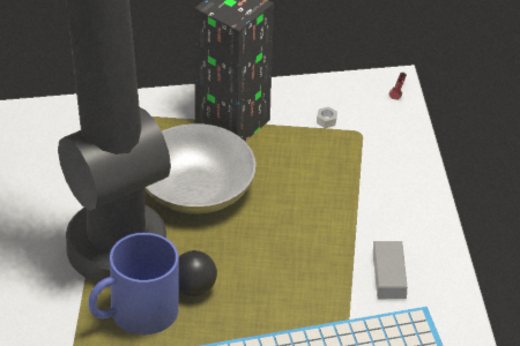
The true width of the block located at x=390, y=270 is 0.04 m.
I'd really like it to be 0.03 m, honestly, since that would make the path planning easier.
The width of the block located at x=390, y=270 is 0.04 m.
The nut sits 3.44 m from the camera.
